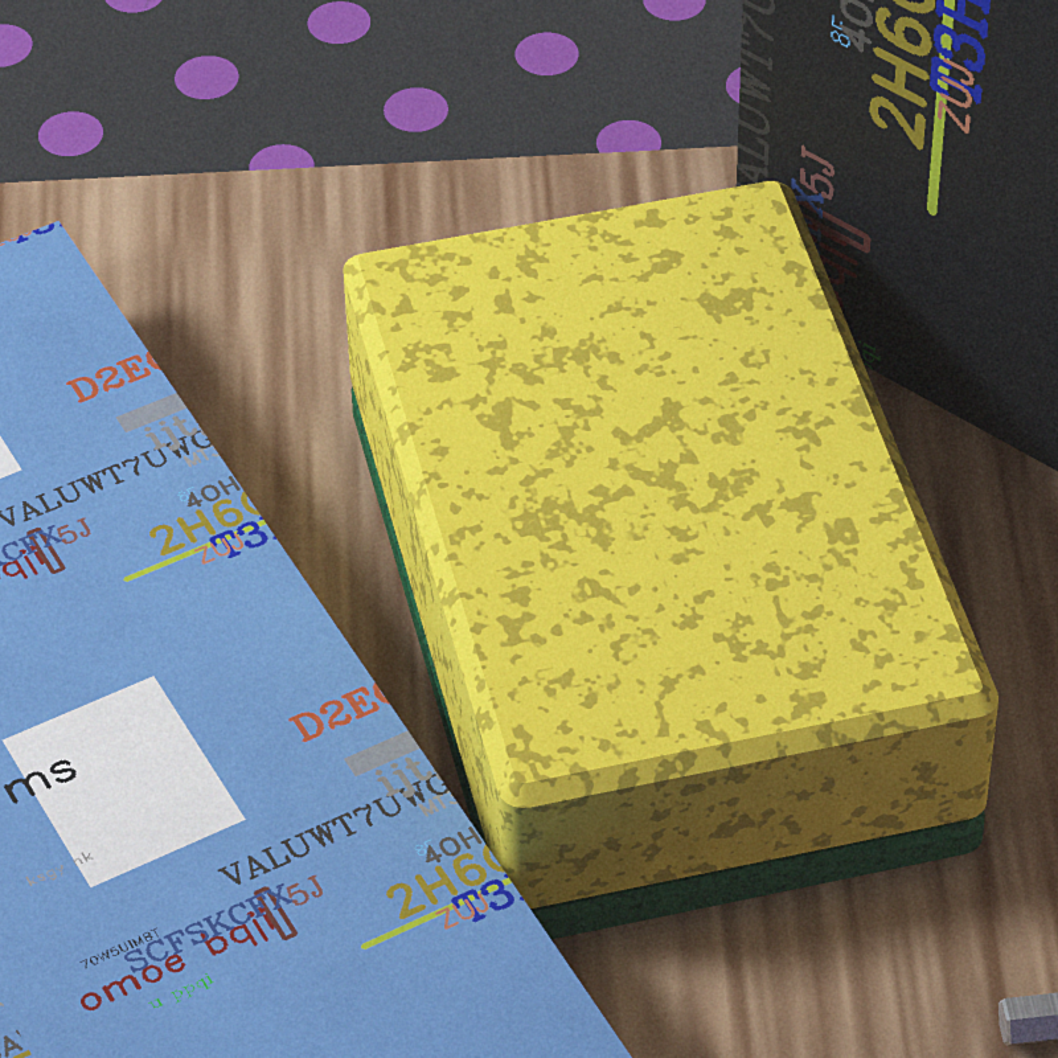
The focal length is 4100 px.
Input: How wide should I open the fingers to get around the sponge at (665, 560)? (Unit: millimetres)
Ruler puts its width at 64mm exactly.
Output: 64mm
